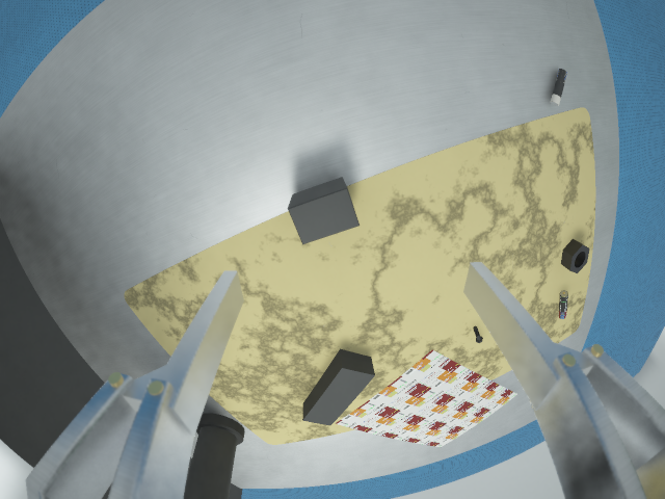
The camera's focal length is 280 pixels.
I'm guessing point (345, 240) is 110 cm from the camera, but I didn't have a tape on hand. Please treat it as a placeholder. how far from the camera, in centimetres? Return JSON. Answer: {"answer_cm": 26.3}
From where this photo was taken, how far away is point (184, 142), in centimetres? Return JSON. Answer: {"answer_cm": 21.5}
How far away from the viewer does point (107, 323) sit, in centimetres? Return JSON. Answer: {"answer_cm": 29.9}
